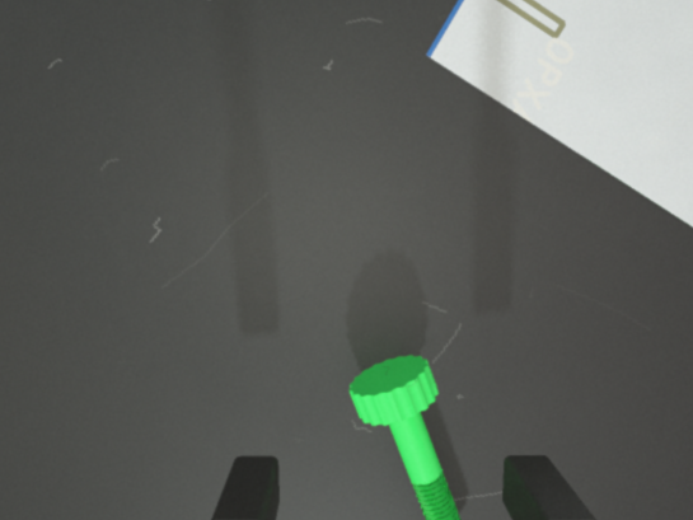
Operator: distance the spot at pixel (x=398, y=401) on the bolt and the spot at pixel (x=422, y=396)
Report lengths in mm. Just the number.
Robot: 6
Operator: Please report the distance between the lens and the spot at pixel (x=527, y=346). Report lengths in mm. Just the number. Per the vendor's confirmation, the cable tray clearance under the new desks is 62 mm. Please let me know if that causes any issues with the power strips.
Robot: 131
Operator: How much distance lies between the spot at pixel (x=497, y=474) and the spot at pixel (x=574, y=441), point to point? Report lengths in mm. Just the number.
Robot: 21
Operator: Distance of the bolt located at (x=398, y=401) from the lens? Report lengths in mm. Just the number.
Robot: 111
